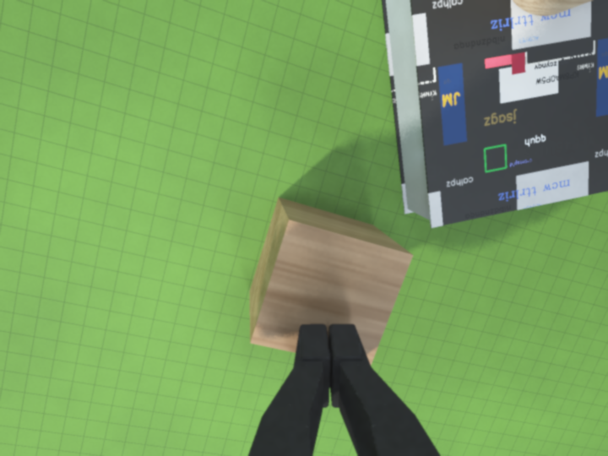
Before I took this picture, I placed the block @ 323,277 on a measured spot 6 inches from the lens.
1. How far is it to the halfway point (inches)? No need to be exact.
3
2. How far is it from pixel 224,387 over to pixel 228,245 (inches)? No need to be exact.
3
